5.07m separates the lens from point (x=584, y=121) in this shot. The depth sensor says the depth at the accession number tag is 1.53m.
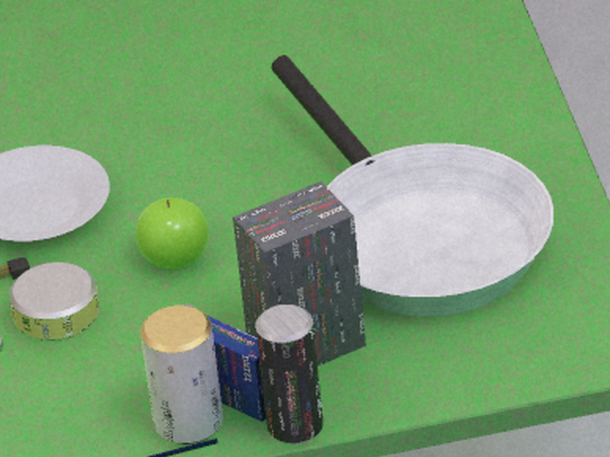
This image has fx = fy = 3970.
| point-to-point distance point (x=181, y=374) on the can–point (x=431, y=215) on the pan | 0.4m. |
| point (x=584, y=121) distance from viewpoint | 5.07m. |
